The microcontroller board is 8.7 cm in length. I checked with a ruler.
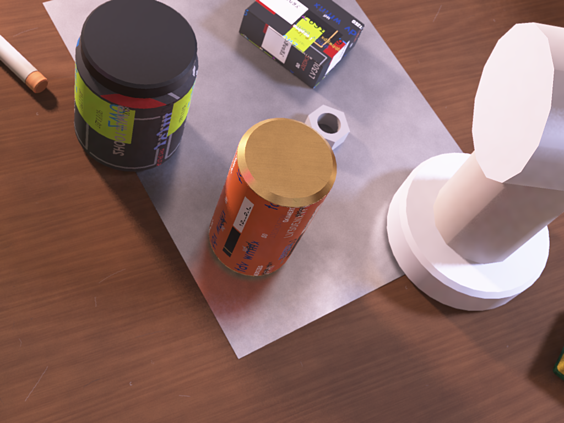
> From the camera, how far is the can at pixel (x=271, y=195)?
48.5 cm
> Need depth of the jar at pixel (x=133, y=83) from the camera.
50.9 cm
